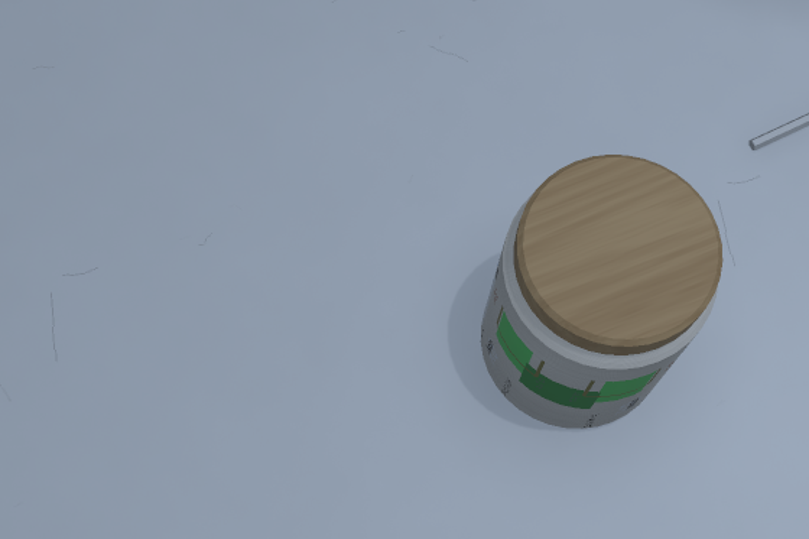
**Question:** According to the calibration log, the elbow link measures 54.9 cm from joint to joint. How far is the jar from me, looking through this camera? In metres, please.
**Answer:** 0.478

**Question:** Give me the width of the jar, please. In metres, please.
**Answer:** 0.077

